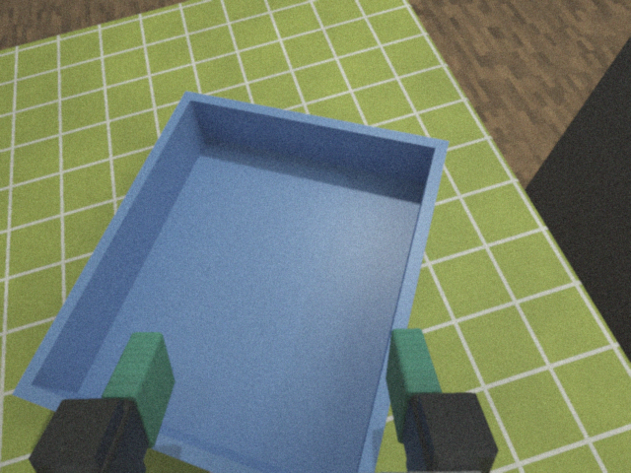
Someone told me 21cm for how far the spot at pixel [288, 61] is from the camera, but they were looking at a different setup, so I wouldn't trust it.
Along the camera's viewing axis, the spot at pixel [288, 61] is 29cm out.
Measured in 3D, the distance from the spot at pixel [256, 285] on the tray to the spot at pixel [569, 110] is 105cm.
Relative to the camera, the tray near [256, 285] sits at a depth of 22cm.
